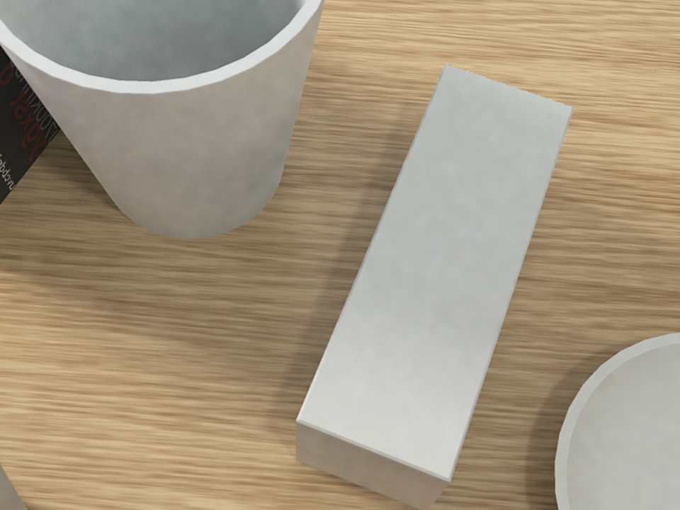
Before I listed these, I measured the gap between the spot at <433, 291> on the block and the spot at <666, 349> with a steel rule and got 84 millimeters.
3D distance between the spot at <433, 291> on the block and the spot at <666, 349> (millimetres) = 84
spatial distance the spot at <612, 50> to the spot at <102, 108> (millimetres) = 228
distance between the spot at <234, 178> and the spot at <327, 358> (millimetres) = 68
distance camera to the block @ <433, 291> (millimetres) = 270
